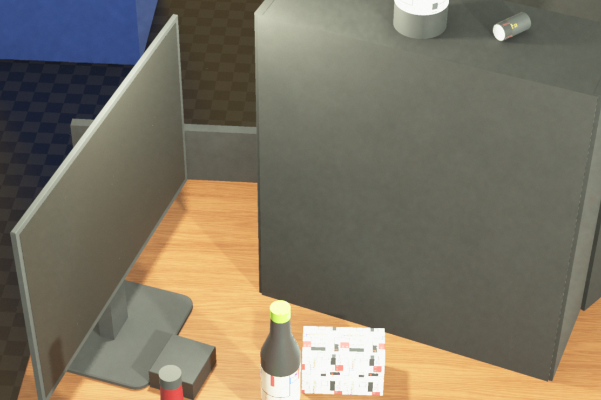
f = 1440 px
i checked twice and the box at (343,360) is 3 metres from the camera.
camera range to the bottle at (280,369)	2.88 metres
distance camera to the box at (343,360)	3 metres
